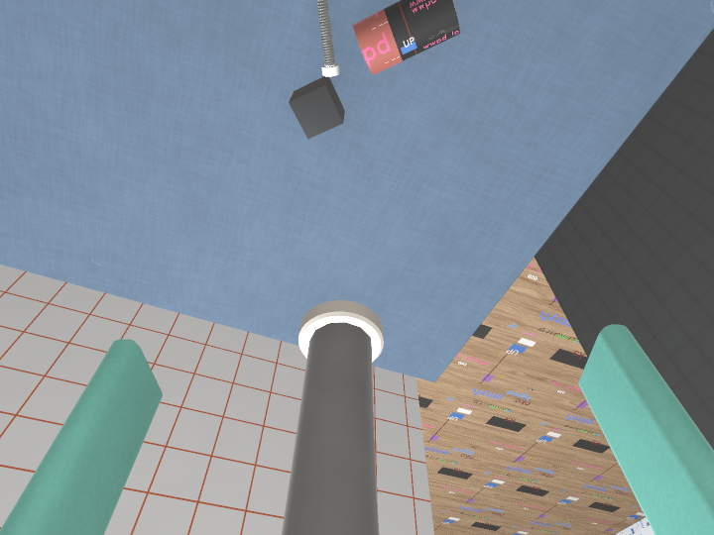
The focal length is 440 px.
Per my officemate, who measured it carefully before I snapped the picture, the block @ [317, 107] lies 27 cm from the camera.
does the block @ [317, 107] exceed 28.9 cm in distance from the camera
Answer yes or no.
no
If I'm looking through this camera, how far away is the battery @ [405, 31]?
24.1 cm
